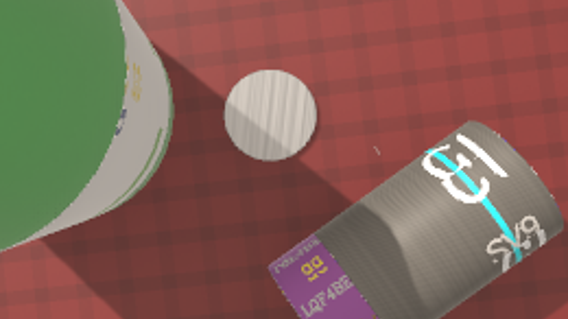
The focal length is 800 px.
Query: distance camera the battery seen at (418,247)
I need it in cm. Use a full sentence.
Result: The camera depth at the battery seen at (418,247) is 18.3 cm.
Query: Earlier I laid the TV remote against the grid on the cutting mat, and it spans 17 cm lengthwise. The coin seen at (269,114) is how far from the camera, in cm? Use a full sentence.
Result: In camera coordinates, the coin seen at (269,114) has a depth of 21.2 cm.
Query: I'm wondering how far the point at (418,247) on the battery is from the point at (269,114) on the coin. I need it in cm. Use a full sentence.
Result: The point at (269,114) on the coin and the point at (418,247) on the battery are 5.4 cm apart.
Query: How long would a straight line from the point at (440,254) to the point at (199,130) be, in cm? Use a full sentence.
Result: From the point at (440,254) to the point at (199,130) it is 7 cm.
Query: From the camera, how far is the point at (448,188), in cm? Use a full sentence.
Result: The depth of the point at (448,188) is 18.6 cm.
